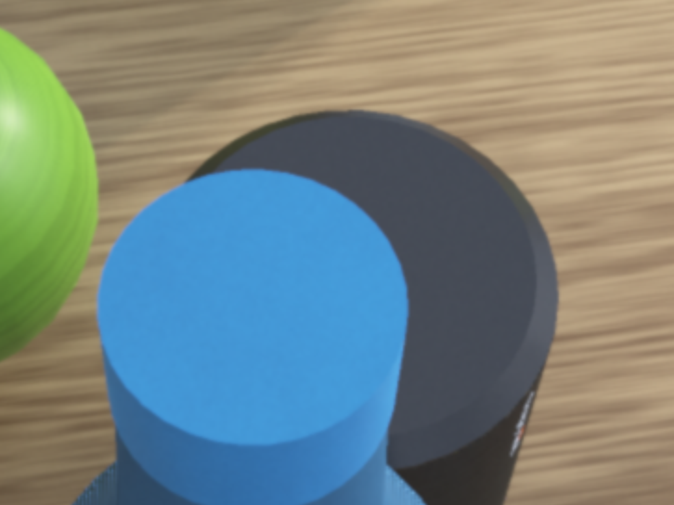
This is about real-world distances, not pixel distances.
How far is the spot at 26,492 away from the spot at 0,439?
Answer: 14 millimeters
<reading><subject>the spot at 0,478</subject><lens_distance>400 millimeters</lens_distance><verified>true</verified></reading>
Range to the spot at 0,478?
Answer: 400 millimeters
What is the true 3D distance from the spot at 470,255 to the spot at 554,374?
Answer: 122 millimeters
